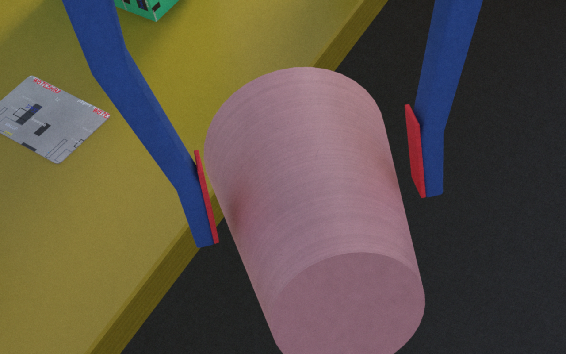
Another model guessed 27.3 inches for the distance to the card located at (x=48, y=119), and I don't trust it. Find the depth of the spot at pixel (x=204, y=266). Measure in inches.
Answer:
61 inches
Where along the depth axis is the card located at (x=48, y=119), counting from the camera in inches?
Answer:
31.5 inches
